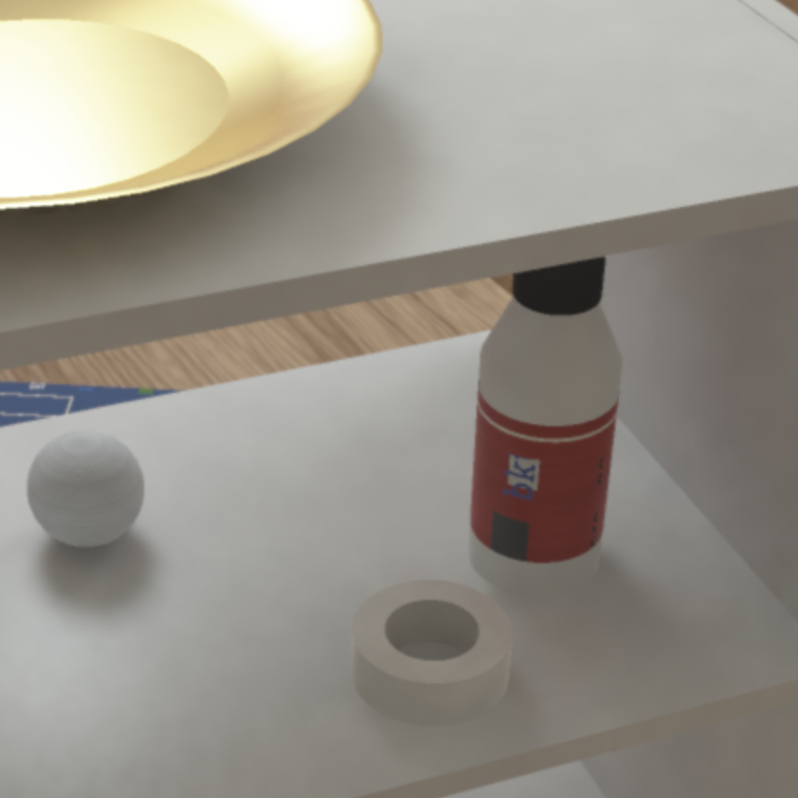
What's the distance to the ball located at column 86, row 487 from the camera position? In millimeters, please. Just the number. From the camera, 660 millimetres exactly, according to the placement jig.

660

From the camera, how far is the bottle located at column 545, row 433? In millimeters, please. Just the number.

626

